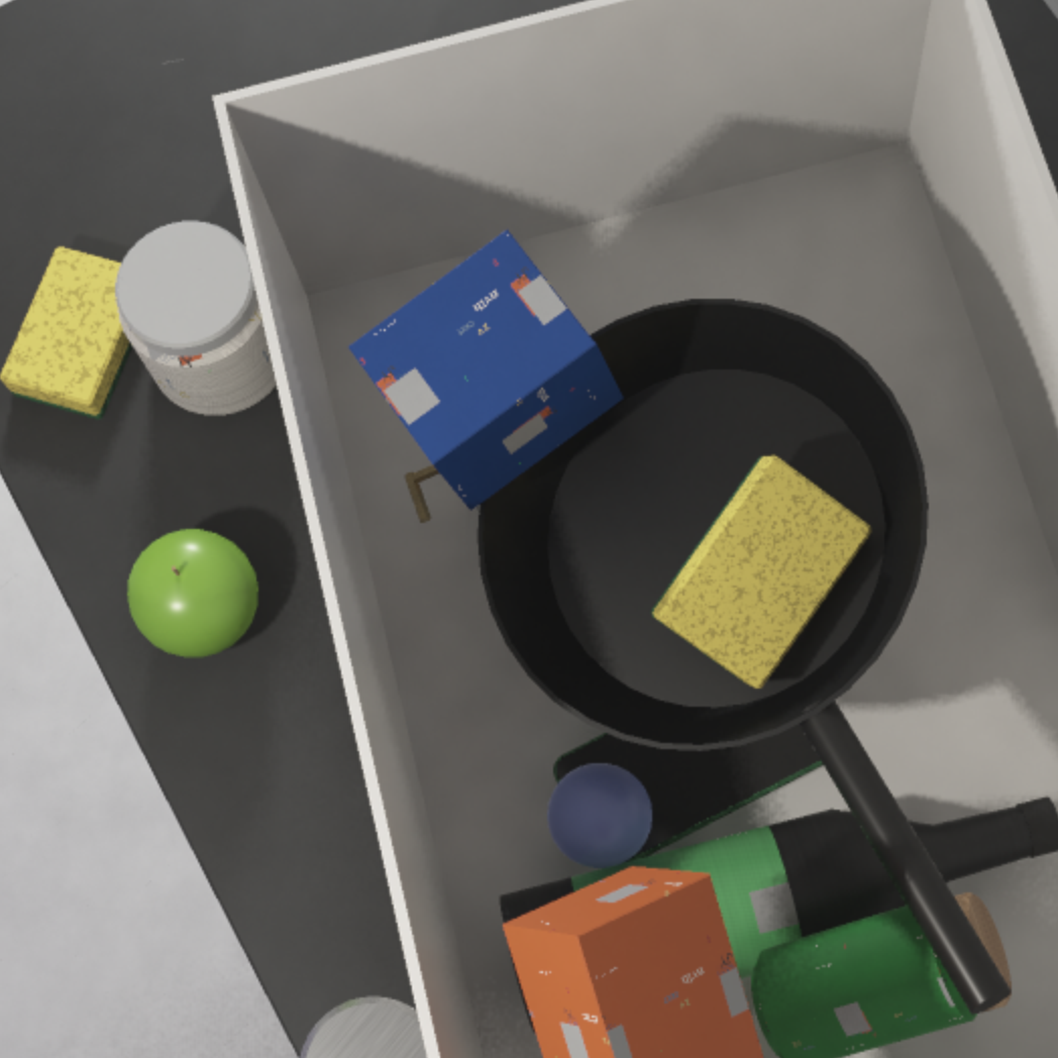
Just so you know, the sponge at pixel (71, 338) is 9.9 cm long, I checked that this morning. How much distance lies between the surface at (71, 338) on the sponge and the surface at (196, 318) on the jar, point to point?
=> roughly 12.1 cm
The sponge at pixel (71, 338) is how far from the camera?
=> roughly 122.5 cm
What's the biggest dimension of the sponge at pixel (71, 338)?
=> 9.9 cm
